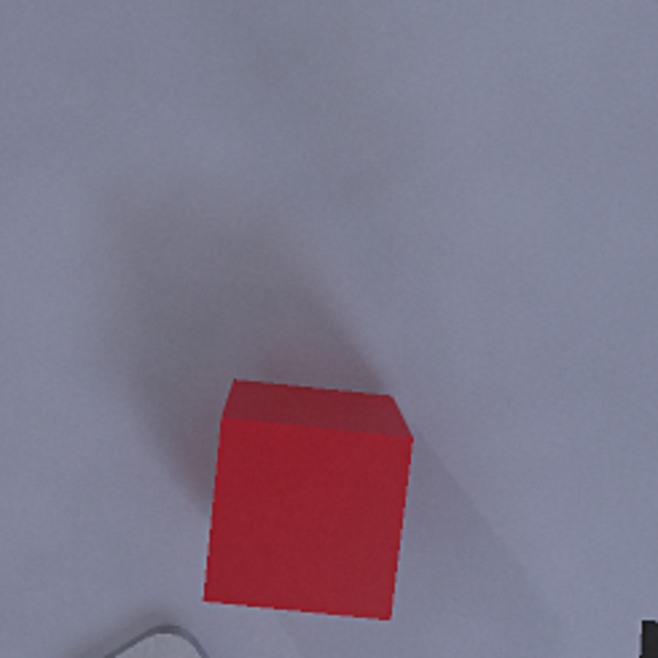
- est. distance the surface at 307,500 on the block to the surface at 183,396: 3.7 cm
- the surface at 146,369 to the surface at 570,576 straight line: 8.5 cm
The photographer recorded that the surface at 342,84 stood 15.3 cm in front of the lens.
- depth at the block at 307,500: 13.4 cm
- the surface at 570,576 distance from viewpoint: 16.7 cm
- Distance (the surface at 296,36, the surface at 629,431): 9.1 cm
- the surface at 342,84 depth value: 15.3 cm
